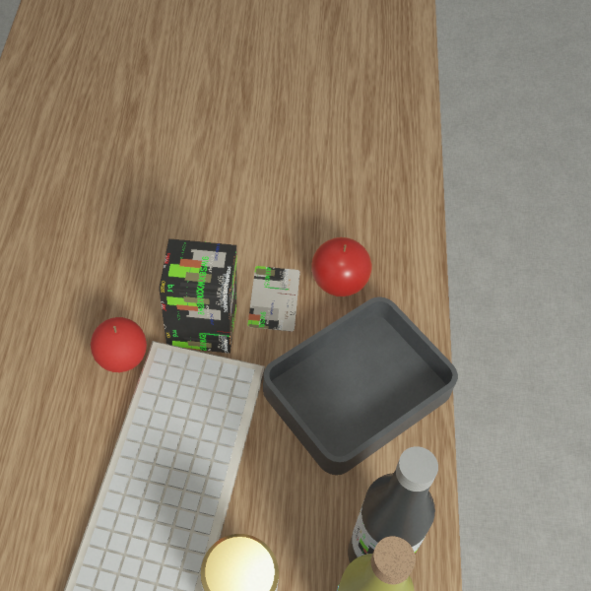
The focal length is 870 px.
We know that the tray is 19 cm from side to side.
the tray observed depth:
100 cm
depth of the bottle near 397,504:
73.5 cm
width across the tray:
19 cm
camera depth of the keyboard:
87 cm
